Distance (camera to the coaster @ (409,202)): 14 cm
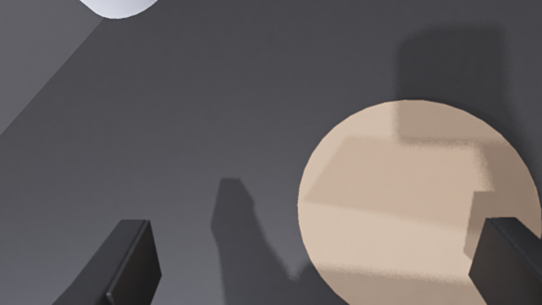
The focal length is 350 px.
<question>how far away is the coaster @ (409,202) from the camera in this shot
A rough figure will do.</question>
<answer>The coaster @ (409,202) sits 14 cm from the camera.</answer>
